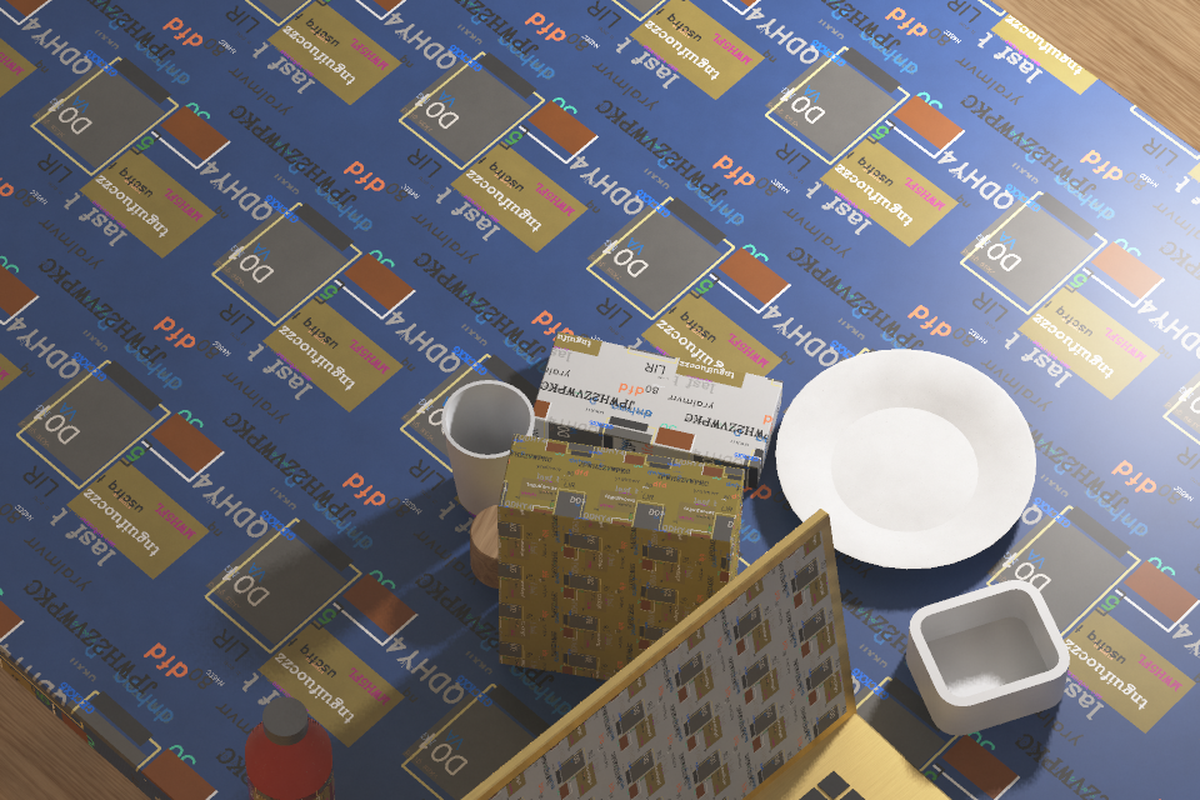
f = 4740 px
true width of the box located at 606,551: 0.16 m
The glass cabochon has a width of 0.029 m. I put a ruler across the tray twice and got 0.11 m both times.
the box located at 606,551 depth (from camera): 3.33 m
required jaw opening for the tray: 0.11 m
